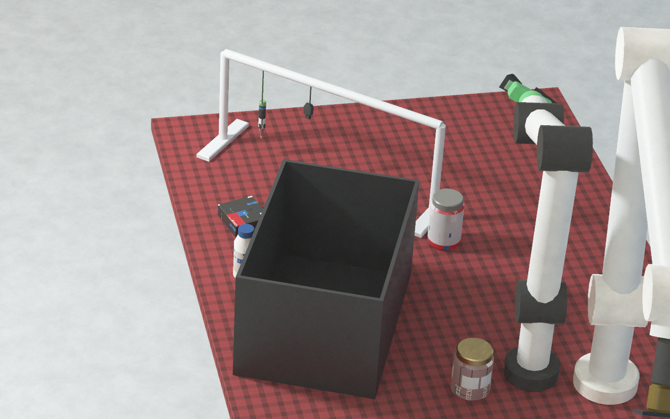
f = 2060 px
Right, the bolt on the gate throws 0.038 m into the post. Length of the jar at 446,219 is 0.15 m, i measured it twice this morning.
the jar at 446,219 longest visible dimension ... 0.15 m
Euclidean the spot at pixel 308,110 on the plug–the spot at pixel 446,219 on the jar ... 0.47 m
